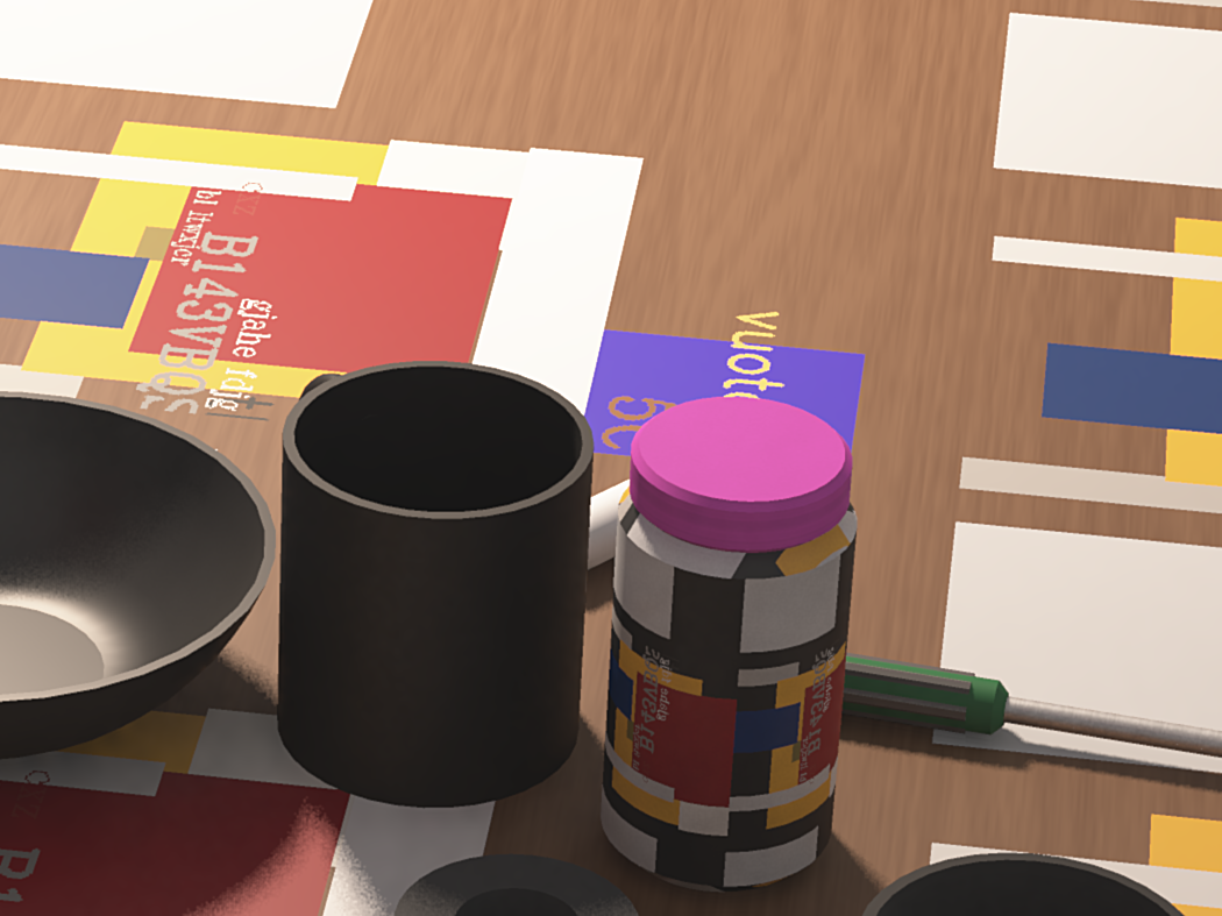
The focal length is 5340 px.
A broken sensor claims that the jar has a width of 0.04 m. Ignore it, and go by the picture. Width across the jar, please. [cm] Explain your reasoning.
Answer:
Distance from the camera ≈ 136.2 cm
Edges: (611, 637), (846, 650)
Apparent size = √((846 - 611)² + (650 - 637)²) = 235 px
Physical size = distance from the camera × apparent size / focal length = 136.2 × 235 / 5340 = 6.0 cm
